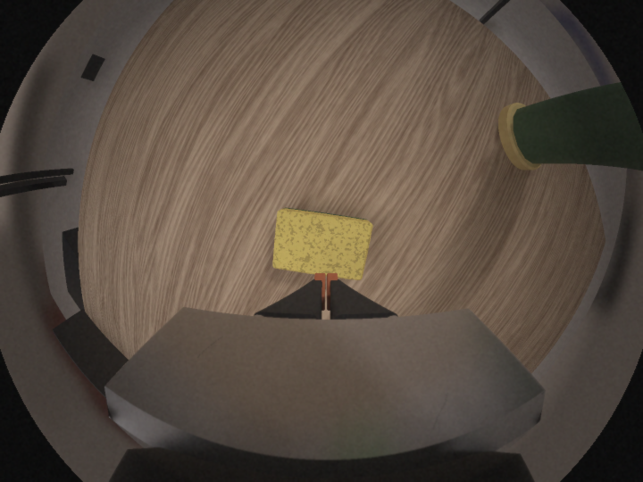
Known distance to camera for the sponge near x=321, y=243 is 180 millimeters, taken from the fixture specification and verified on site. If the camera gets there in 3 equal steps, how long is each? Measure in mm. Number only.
60
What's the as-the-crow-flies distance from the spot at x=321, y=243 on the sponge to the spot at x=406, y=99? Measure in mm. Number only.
169
